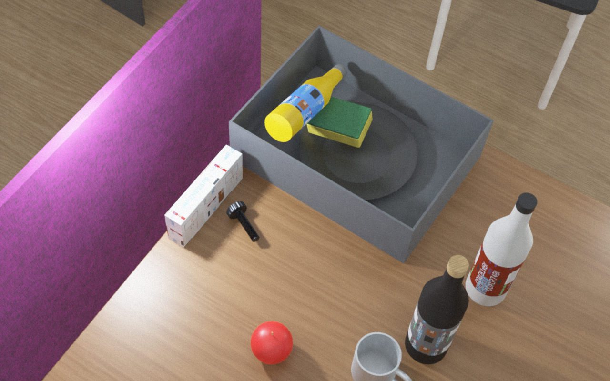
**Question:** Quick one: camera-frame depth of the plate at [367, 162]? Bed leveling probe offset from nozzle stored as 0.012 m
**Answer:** It's 1.8 m away.

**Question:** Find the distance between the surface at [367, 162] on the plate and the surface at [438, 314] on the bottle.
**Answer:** Roughly 0.46 m.

